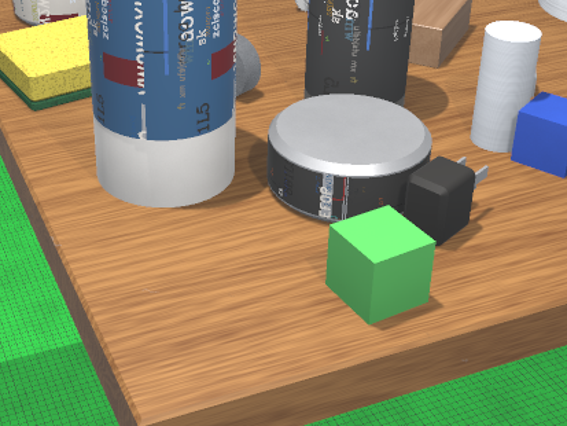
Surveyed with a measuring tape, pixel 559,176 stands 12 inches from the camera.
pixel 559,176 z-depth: 12 inches
